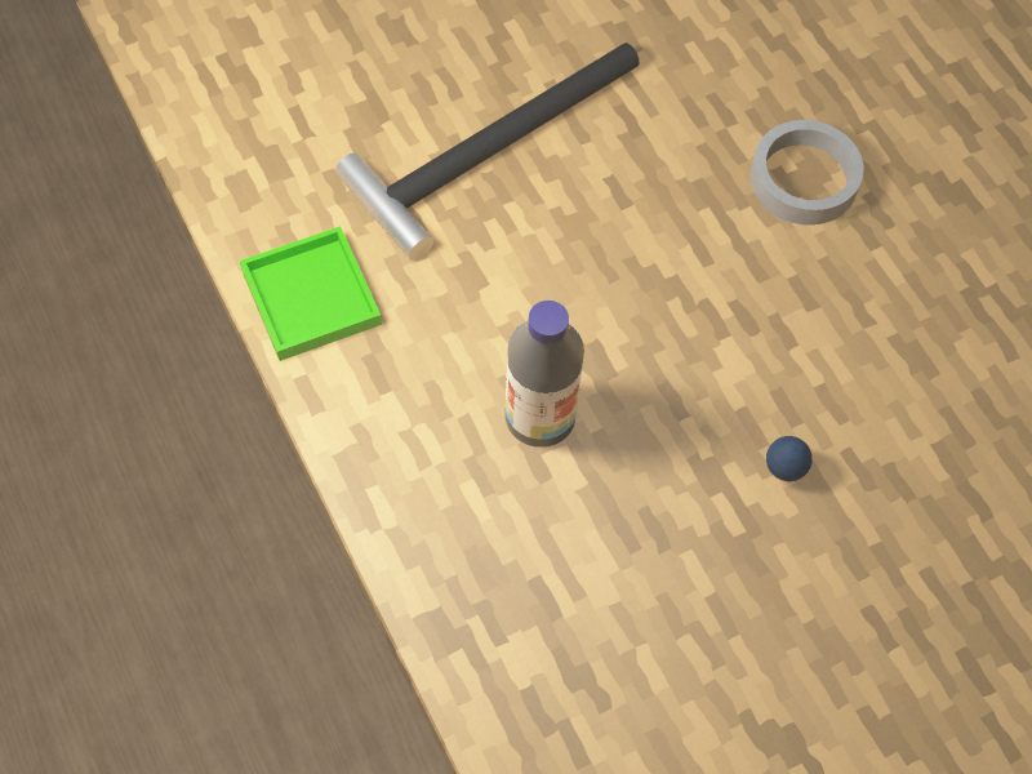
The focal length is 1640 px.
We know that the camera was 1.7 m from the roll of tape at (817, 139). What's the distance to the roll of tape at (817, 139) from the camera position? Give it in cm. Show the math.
Depth ≈ 170.0 cm (from the question)
So the depth is 170.0 cm.
